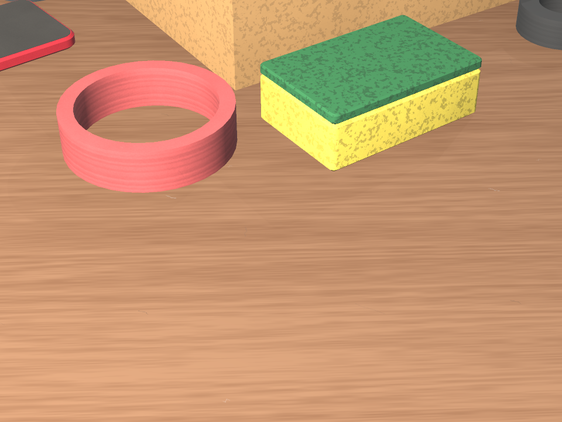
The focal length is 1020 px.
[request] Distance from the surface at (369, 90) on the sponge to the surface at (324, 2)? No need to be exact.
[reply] Around 10 cm
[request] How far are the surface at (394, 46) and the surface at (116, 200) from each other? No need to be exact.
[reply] Around 18 cm
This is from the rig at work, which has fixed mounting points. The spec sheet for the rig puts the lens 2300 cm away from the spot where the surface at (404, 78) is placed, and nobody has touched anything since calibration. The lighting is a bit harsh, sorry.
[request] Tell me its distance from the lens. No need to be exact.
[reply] Roughly 53 cm. The 2300 cm figure must have the wrong number or unit.
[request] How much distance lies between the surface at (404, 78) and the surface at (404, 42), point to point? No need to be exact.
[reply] Around 4 cm
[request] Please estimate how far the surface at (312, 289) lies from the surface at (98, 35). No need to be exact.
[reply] Around 28 cm
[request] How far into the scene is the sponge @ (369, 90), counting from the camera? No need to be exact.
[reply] Around 53 cm
